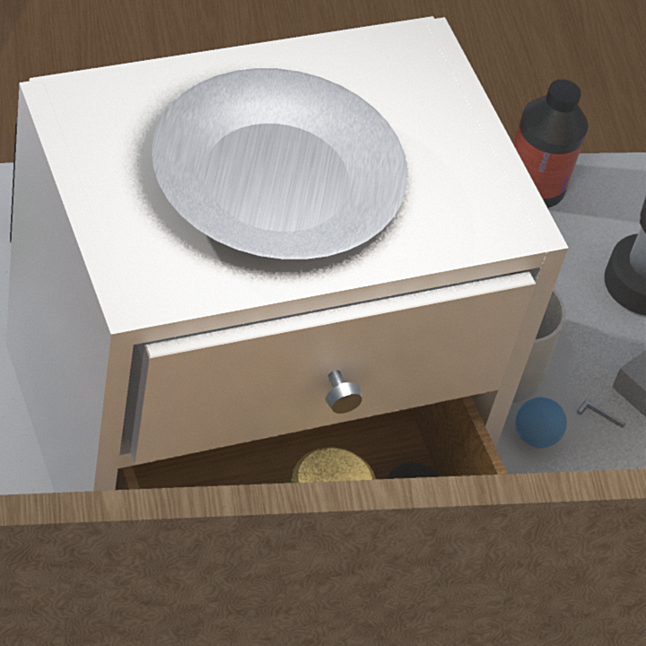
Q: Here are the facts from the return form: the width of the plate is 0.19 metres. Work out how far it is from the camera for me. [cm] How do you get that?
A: Physical size ≈ 19.0 cm (from the question)
Opposite edges: (152, 145), (406, 181)
Apparent size = √((406 − 152)² + (181 − 145)²) = 257 px
Focal length ≈ 2160 px
Distance = focal length × physical size / apparent size = 2160 × 19.0 / 257 = 159.7 cm
